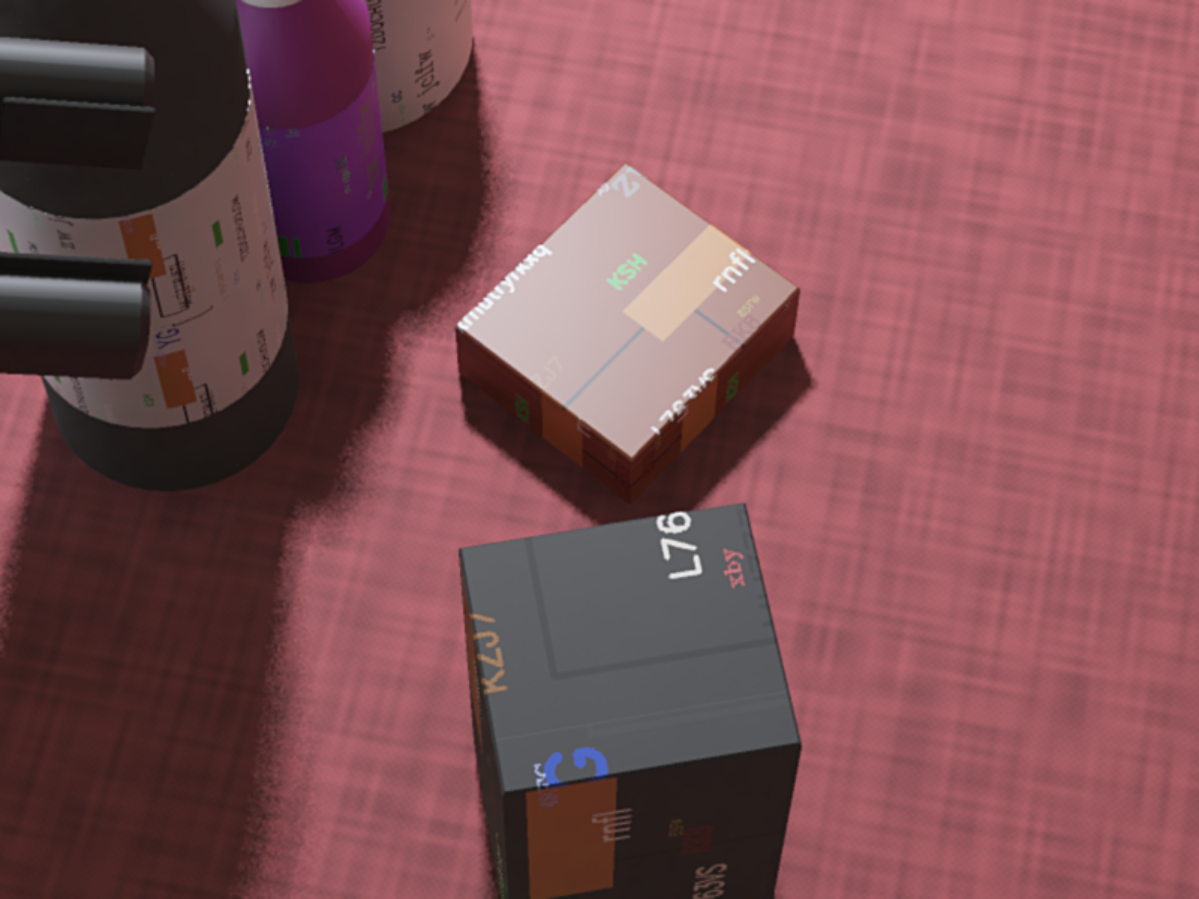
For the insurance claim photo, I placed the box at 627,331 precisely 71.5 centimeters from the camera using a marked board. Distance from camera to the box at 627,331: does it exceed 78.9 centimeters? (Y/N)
N.
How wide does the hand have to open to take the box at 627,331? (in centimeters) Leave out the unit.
7
